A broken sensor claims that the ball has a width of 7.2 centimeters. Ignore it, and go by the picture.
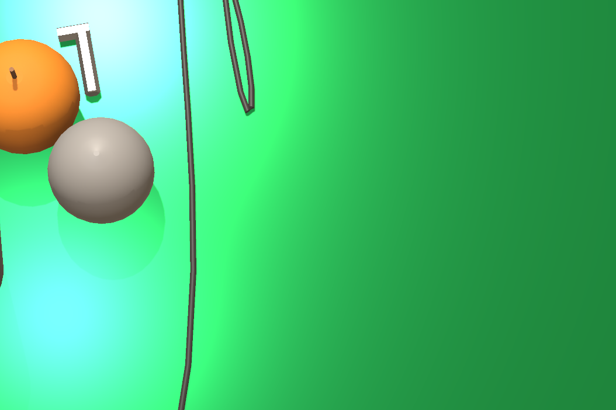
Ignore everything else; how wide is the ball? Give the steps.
Depth ≈ 71.3 cm
Edges: (63, 132), (139, 208)
Size in the image = √((139 - 63)² + (208 - 132)²) = 107 px
Focal length ≈ 1360 px
Actual size = depth × size in the image / focal length = 71.3 × 107 / 1360 = 5.6 cm
